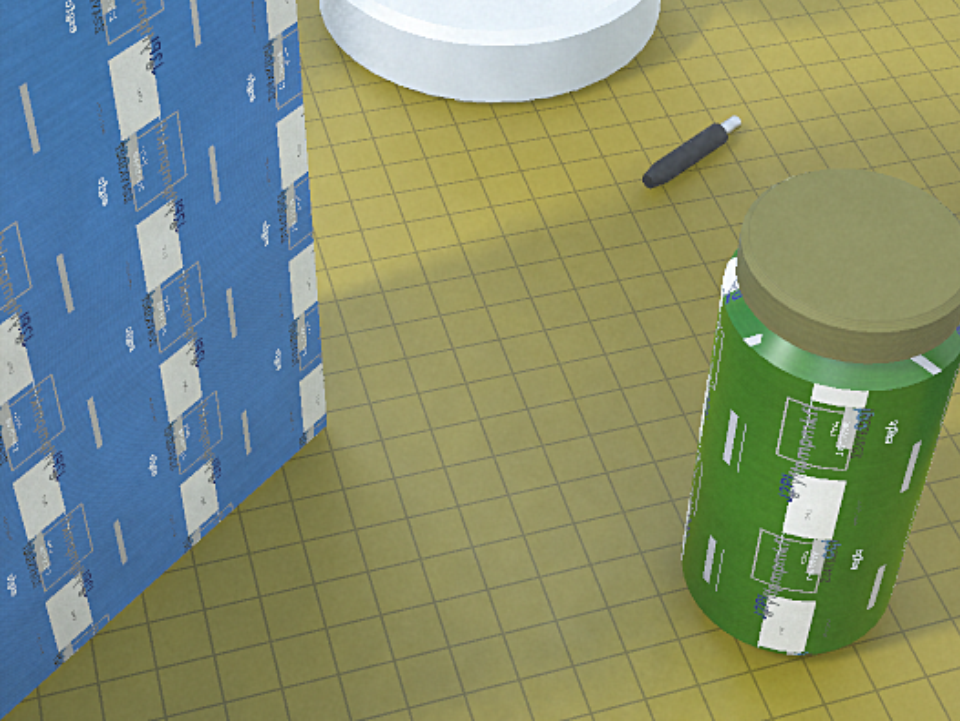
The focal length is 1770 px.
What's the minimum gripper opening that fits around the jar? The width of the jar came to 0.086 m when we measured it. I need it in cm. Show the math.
True size = 8.6 cm (as stated)
There's nothing to calculate: the width is 8.6 cm.
